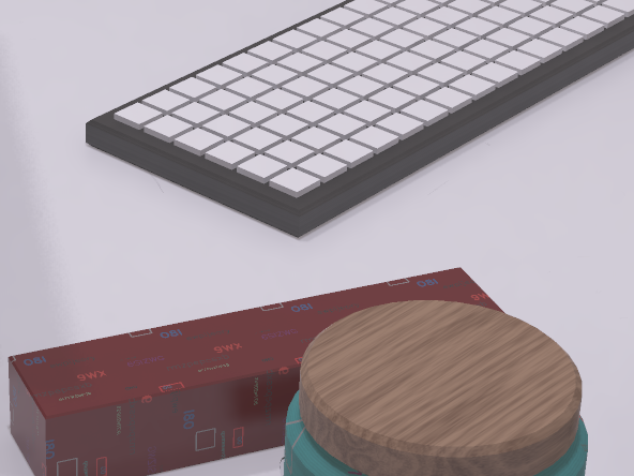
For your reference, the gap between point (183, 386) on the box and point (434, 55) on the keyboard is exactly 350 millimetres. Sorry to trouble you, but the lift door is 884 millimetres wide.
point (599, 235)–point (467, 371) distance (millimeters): 372
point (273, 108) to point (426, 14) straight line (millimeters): 140
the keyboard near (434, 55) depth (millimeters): 1122
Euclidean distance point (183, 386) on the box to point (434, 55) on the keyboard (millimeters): 350
